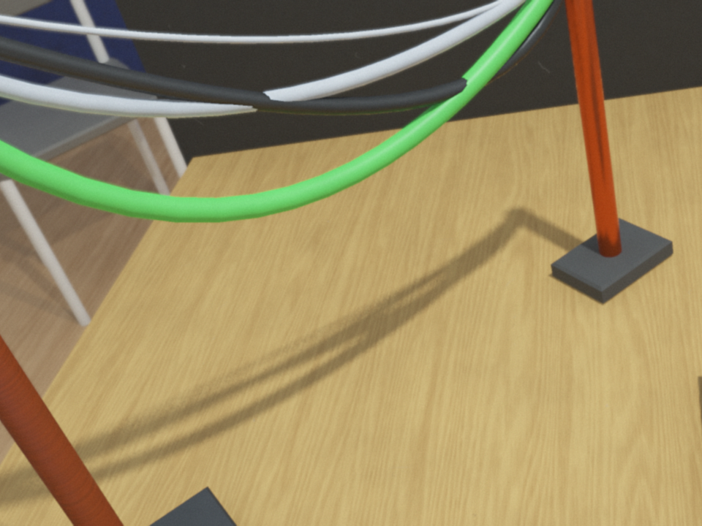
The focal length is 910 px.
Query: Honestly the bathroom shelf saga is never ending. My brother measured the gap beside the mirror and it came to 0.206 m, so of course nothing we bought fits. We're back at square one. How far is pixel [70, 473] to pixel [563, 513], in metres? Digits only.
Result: 0.267
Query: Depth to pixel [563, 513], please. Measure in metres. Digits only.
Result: 0.509
